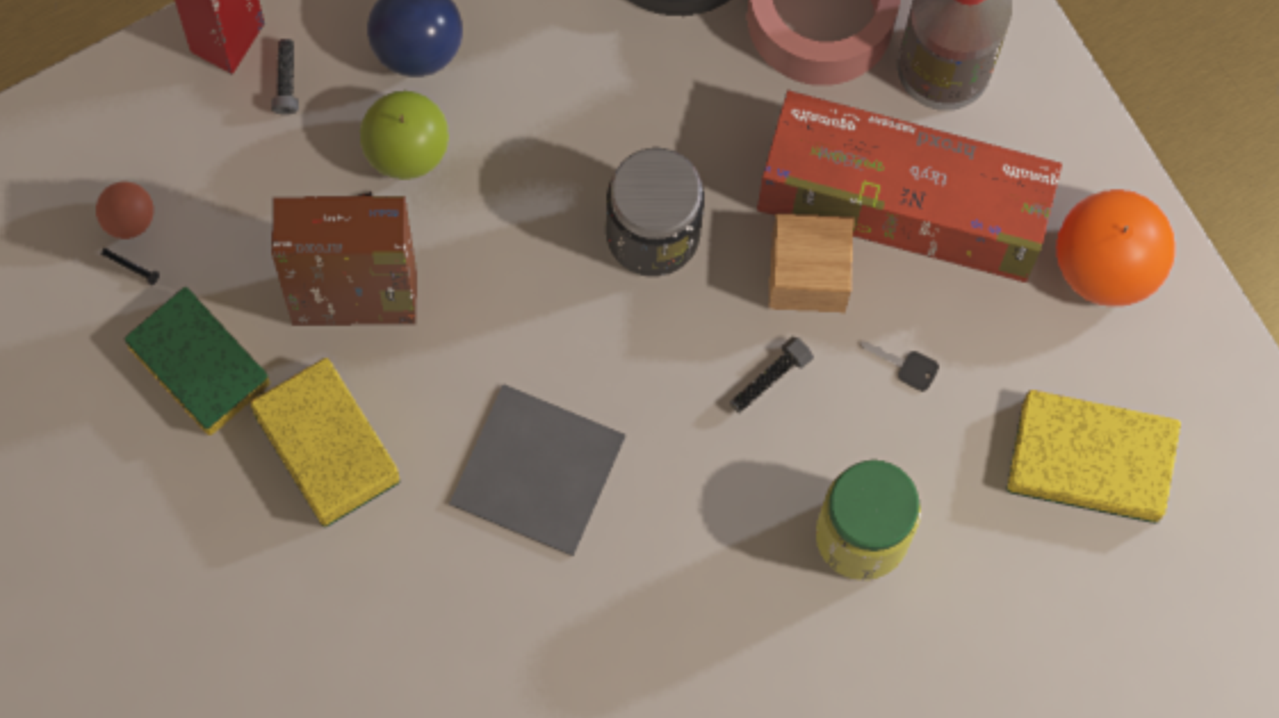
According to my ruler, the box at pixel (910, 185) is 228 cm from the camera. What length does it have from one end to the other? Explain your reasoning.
Depth ≈ 228.0 cm, as given
Edges: (772, 150), (1045, 223)
Size in pixels = sqrt((1045 - 772)^2 + (223 - 150)^2) = 283 px
Focal length ≈ 3370 px
Real size = depth * size in pixels / focal length = 228.0 * 283 / 3370 = 19.1 cm
